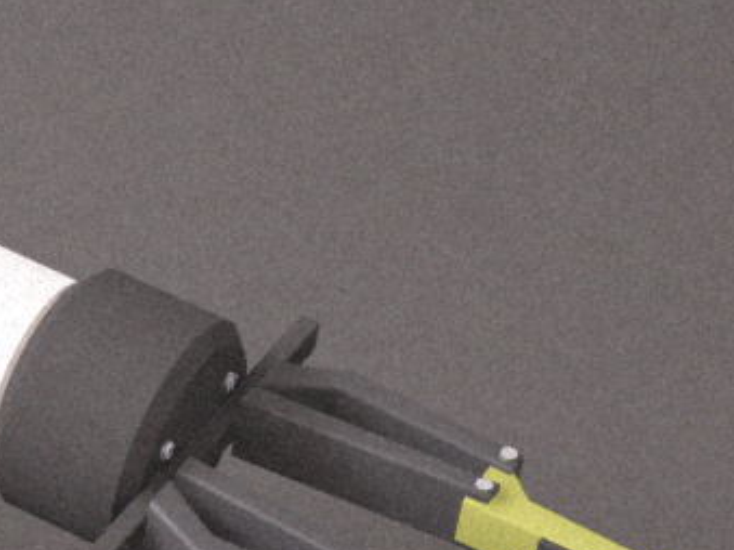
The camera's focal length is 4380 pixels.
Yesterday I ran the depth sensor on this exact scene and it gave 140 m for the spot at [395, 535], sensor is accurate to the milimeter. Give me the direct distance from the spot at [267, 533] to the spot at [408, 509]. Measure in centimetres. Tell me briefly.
Roughly 4.7 centimetres in a straight line.
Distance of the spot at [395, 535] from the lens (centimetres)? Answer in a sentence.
It looks closer to 140.5 centimetres, so I'd double-check that 140 m.
